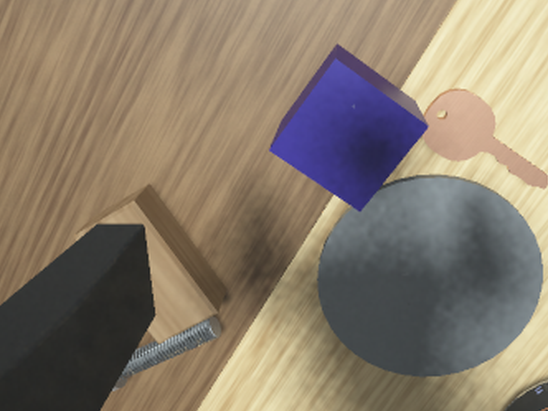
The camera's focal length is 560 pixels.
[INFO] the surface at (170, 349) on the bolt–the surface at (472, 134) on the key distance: 15.6 cm
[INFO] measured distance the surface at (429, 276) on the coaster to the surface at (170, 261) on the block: 10.6 cm
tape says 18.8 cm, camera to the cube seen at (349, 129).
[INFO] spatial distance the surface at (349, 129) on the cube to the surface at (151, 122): 9.1 cm
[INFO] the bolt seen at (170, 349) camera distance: 26.7 cm
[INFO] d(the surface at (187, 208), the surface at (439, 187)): 10.9 cm
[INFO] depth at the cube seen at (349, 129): 18.8 cm
